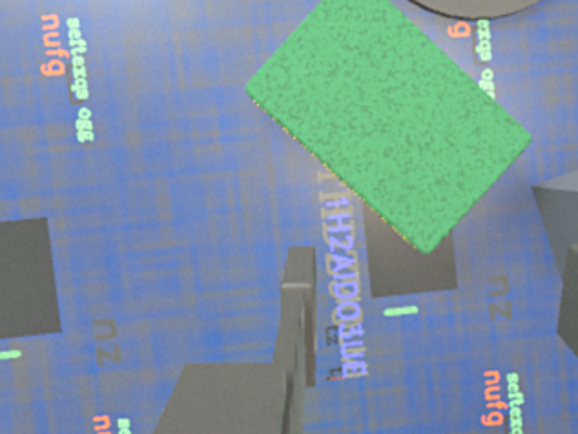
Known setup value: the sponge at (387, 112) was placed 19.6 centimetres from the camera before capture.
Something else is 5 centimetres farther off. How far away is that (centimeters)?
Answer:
24.6
